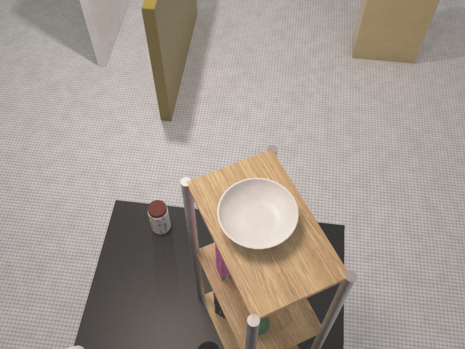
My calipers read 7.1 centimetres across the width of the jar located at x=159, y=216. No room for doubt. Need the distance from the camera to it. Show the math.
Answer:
Real size ≈ 7.1 cm, as given
Endpoints: (149, 219), (168, 214)
Size in pixels = √((168 − 149)² + (219 − 214)²) = 20 px
Focal length ≈ 530 px
Depth = focal length × real size ÷ size in pixels = 530 × 7.1 ÷ 20 = 188.2 cm
